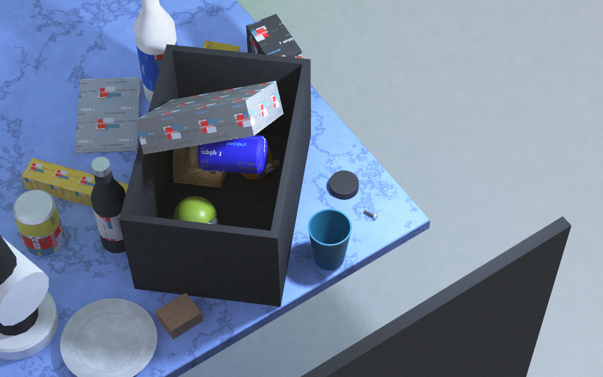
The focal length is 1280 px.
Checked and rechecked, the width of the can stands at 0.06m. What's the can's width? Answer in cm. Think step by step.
True span = 6.0 cm, as given
Answer: 6.0 cm
